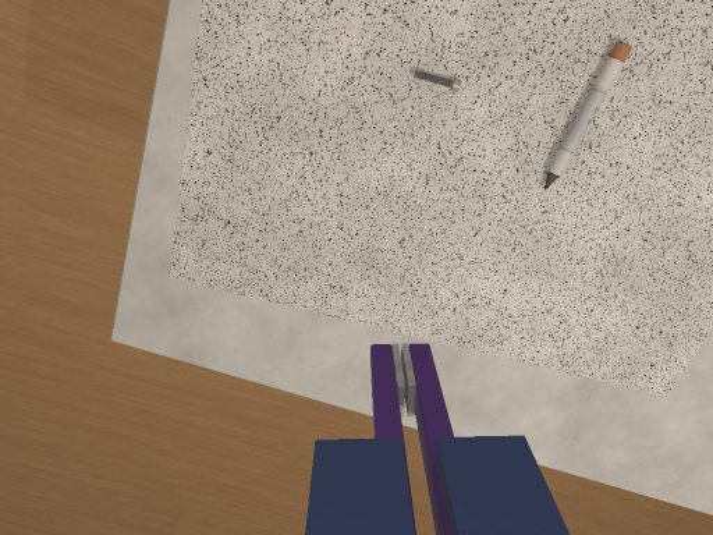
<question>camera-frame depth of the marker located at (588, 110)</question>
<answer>The depth at the marker located at (588, 110) is 14.5 in.</answer>
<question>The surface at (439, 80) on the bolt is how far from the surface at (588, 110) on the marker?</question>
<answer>Between the surface at (588, 110) on the marker and the surface at (439, 80) on the bolt, the distance is 4.7 in.</answer>
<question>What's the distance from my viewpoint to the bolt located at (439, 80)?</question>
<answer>The bolt located at (439, 80) has a depth from the camera of 14.3 in.</answer>
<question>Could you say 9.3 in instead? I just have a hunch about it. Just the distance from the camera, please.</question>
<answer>The depth at the bolt located at (439, 80) is 14.3 in.</answer>
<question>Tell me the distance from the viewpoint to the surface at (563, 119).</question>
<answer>The camera is separated from the surface at (563, 119) by 15 in.</answer>
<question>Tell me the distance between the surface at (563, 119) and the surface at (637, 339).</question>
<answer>Going straight from the surface at (563, 119) to the surface at (637, 339) covers 9.2 in.</answer>
